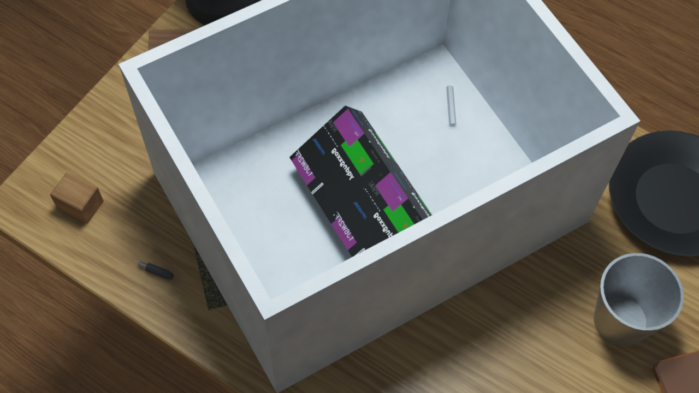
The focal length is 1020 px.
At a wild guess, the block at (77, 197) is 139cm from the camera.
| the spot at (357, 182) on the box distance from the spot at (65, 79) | 113cm |
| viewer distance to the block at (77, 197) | 113cm |
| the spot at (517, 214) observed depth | 100cm |
